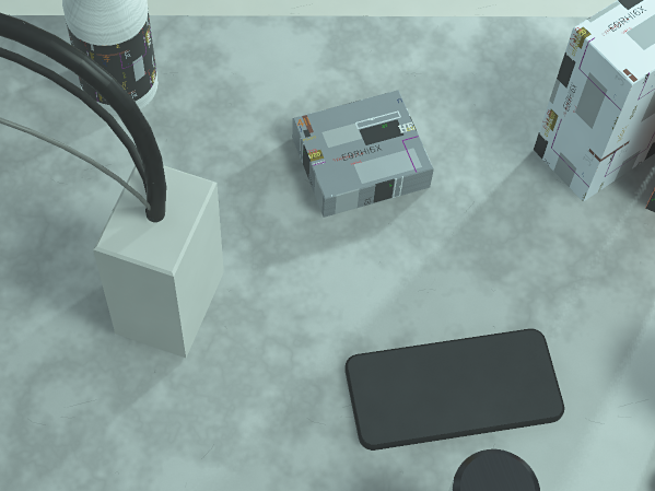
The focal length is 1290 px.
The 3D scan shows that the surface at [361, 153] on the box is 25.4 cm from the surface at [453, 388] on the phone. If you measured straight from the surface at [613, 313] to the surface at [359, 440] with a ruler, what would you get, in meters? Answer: 0.282
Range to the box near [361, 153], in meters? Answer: 1.284
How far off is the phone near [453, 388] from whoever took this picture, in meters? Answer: 1.198
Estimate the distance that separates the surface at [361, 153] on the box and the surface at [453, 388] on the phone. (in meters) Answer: 0.254
